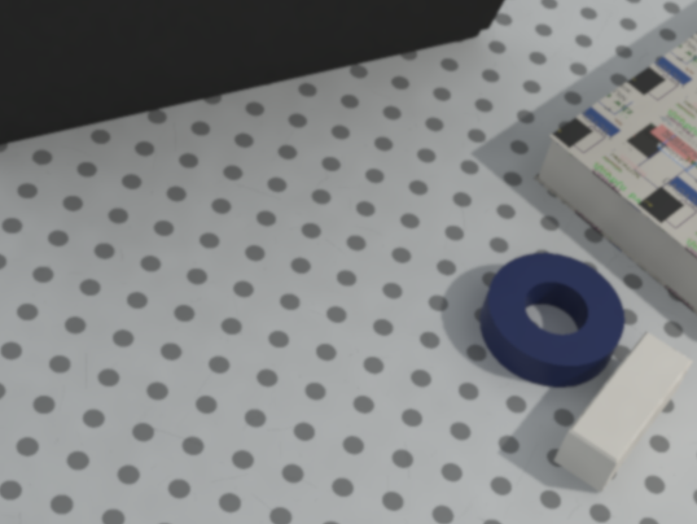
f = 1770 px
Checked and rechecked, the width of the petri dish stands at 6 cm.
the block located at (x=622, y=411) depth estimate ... 83 cm
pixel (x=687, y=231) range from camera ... 90 cm
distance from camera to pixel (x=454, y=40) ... 100 cm
